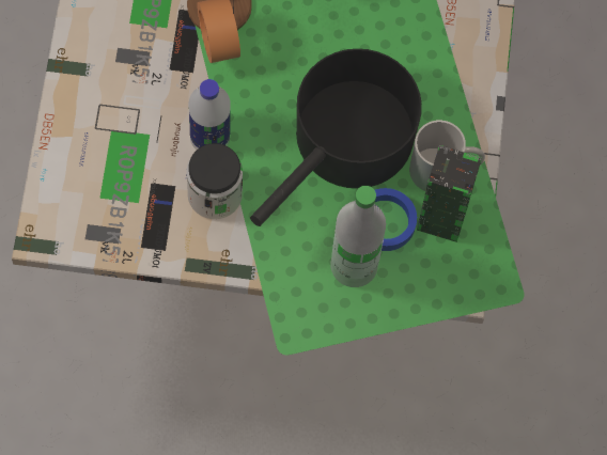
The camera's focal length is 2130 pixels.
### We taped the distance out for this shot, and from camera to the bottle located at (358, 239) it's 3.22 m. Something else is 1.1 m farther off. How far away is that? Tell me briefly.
It works out to 4.32 m.

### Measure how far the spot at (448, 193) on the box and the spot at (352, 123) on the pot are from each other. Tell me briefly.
0.3 m

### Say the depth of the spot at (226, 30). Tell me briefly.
3.4 m from the camera.

